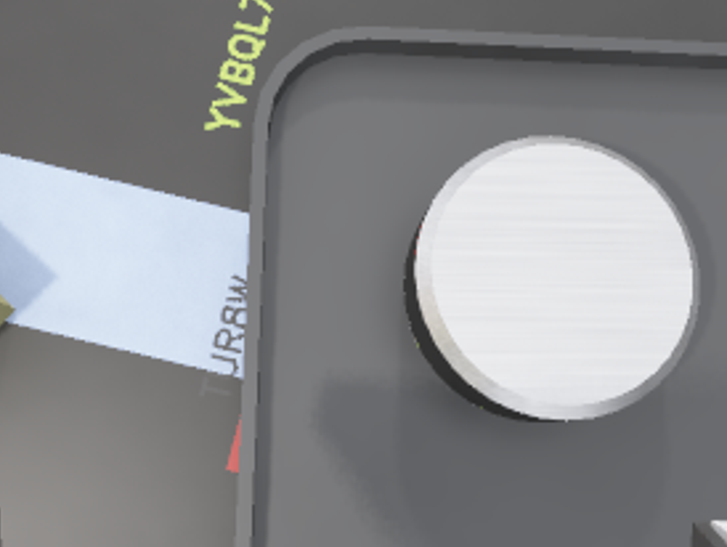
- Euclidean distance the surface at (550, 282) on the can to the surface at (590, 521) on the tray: 0.08 m
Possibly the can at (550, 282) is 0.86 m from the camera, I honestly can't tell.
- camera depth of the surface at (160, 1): 0.299 m
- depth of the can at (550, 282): 0.252 m
